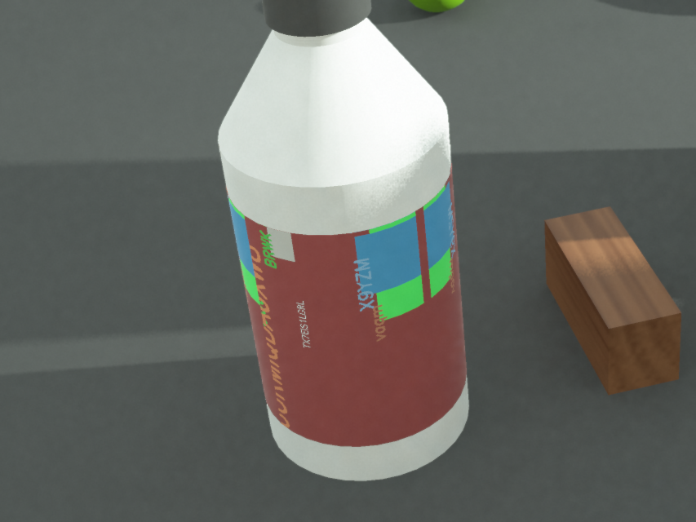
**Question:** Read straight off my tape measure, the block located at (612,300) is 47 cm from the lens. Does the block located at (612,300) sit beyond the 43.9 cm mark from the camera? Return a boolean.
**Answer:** True

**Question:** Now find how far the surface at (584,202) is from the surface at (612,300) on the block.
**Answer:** 10.5 cm.

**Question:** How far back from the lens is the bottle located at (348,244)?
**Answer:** 40.1 cm.

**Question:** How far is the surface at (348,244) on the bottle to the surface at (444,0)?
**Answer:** 32.6 cm.

